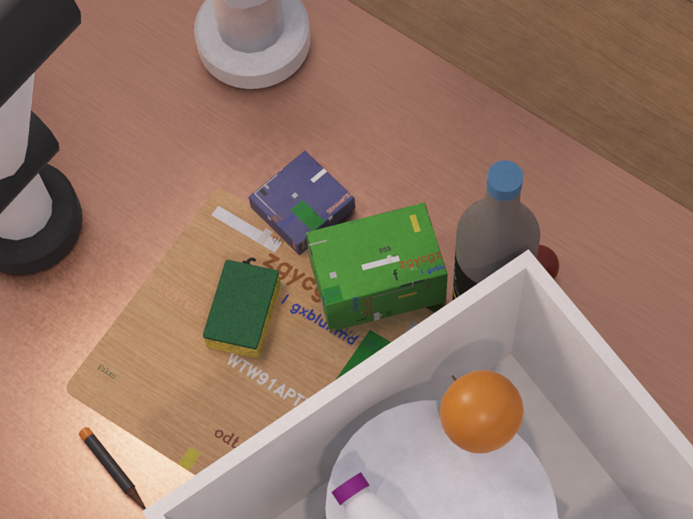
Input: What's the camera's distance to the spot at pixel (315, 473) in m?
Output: about 1.43 meters
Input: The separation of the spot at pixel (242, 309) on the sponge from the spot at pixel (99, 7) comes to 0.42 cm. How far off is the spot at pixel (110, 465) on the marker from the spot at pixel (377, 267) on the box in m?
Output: about 0.32 meters
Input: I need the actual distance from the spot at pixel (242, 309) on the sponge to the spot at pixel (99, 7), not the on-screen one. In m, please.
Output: 0.42 cm can't be right. It looks like about 0.42 meters.
